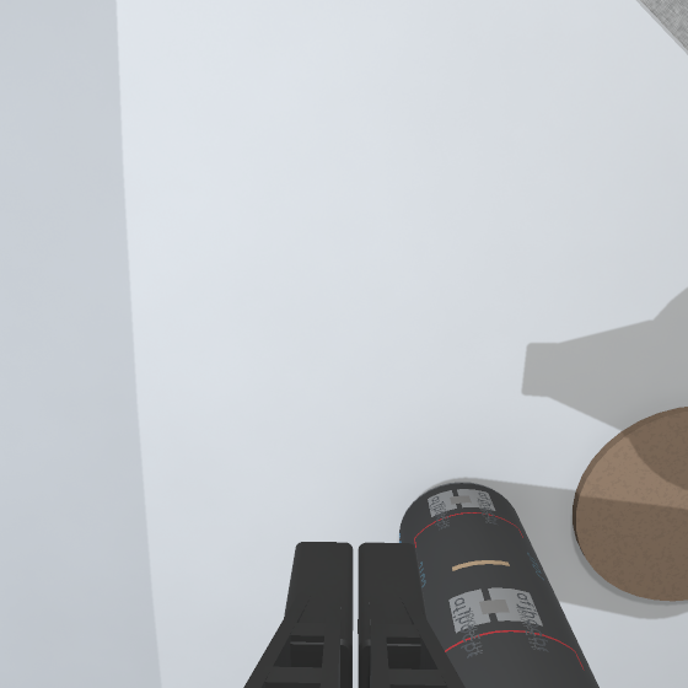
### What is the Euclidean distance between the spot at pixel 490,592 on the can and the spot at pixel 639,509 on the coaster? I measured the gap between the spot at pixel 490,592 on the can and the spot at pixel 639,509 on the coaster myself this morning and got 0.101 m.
0.101 m

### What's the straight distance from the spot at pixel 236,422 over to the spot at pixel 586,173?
0.166 m

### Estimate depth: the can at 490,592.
0.159 m

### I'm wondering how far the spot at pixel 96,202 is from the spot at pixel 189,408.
0.089 m

